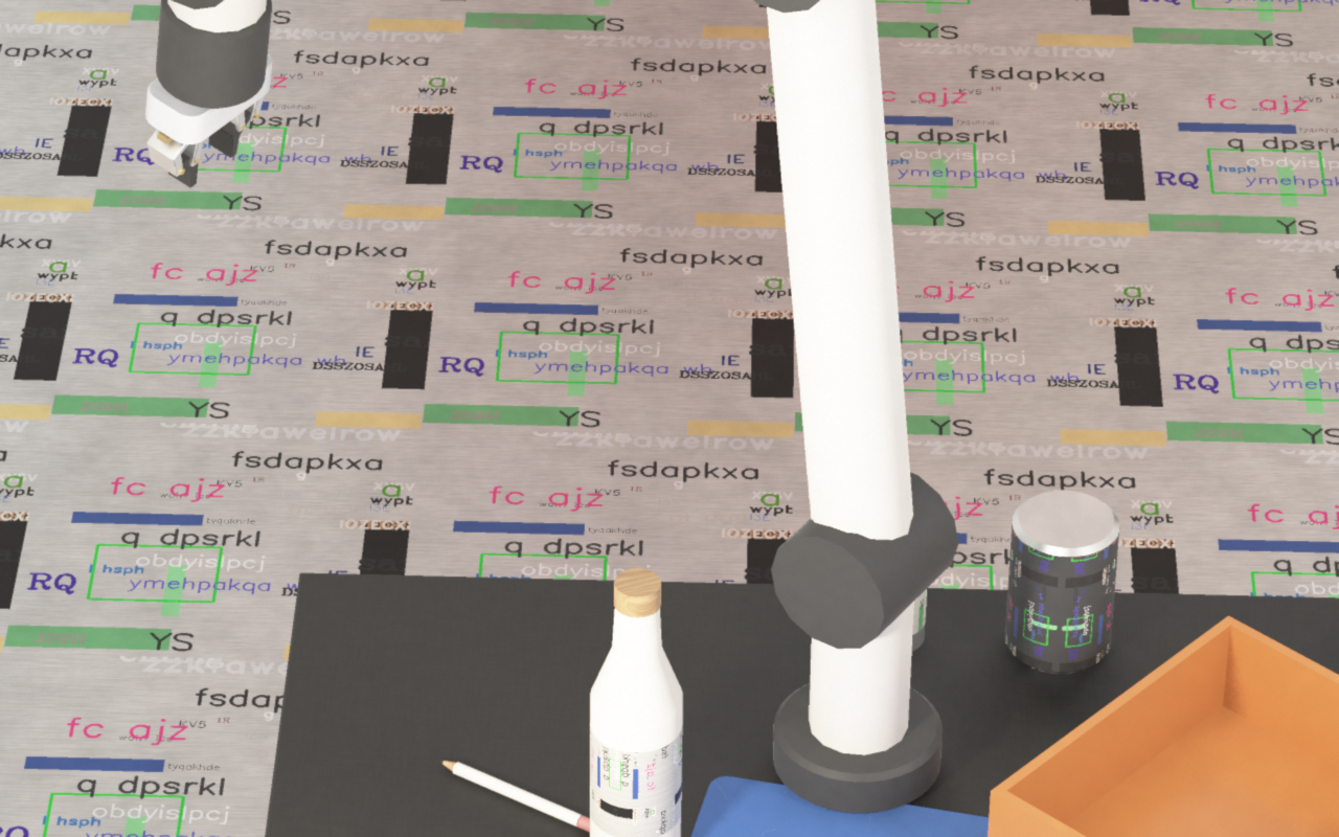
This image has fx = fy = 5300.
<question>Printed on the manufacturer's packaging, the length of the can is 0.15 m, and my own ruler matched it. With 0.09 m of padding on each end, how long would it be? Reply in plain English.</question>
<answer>Going by the figure you gave, it's 0.33 m.</answer>
